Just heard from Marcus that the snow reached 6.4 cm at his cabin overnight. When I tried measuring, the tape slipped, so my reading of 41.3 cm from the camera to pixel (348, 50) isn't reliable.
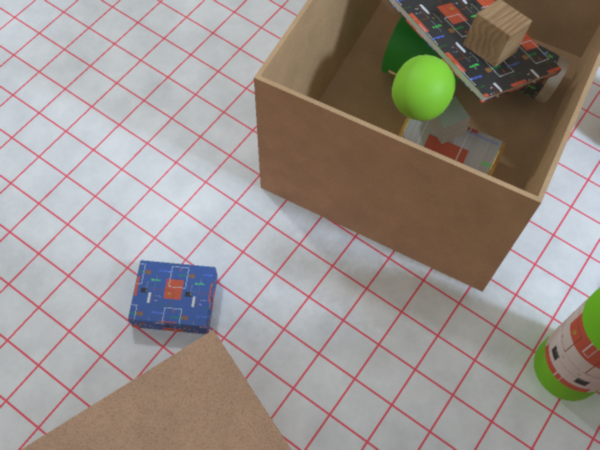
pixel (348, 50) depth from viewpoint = 99.6 cm.
